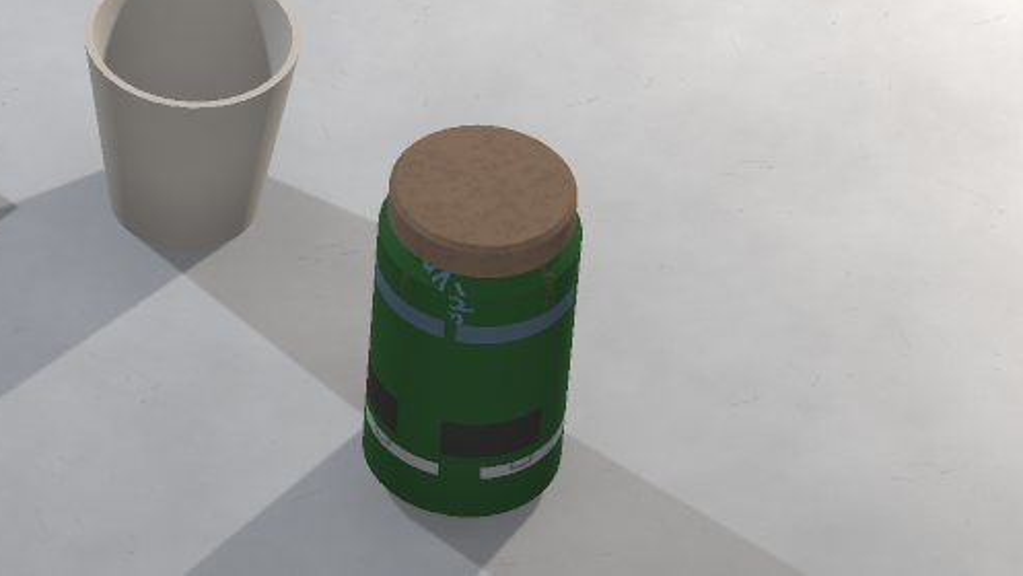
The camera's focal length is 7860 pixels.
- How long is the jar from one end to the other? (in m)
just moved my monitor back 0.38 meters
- 0.14 meters
